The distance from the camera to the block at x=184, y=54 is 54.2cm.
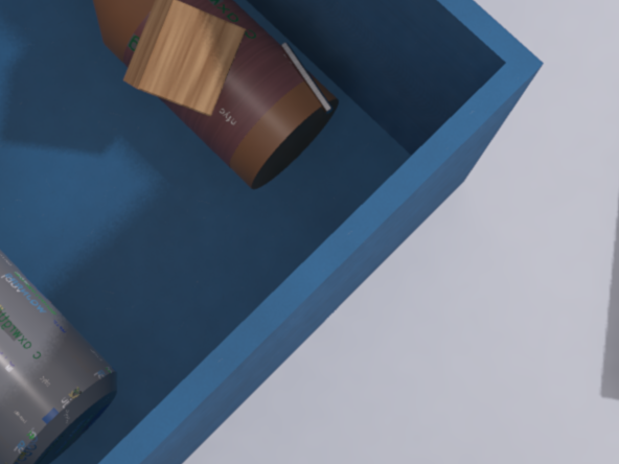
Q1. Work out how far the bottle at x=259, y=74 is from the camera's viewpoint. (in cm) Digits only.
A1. 56.7

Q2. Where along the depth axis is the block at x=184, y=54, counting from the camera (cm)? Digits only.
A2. 54.2

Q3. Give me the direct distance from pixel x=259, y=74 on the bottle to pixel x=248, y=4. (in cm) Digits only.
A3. 8.6

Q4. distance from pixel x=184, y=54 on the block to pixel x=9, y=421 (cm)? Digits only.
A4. 17.7

